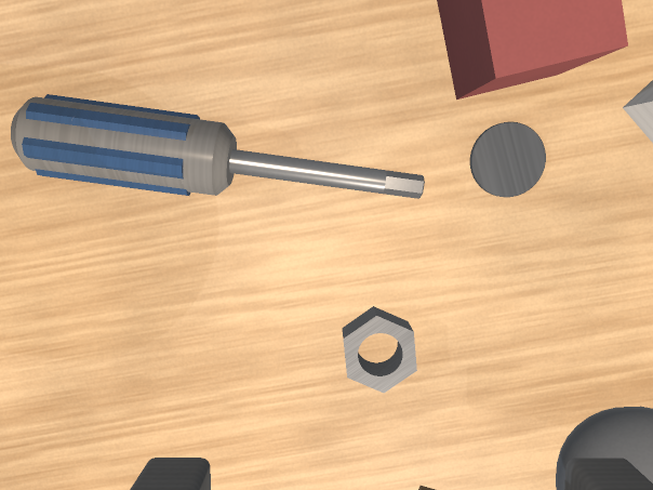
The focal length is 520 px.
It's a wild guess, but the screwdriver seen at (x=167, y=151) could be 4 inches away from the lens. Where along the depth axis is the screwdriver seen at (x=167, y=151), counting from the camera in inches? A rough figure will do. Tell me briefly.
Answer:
The depth is 5 inches.
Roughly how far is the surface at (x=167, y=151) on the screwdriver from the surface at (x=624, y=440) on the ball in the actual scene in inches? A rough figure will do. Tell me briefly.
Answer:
~5 inches
